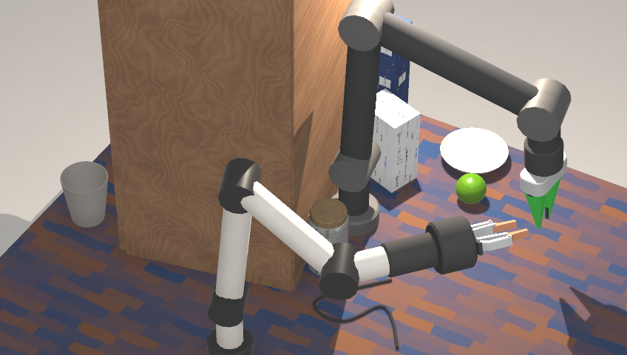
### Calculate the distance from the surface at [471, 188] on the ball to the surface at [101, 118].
about 5 feet

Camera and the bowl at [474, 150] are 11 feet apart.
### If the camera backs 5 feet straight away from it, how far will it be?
16 feet

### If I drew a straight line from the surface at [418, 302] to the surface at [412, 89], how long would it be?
about 5 feet

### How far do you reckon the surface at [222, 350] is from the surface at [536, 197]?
about 2 feet

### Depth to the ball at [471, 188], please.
about 11 feet

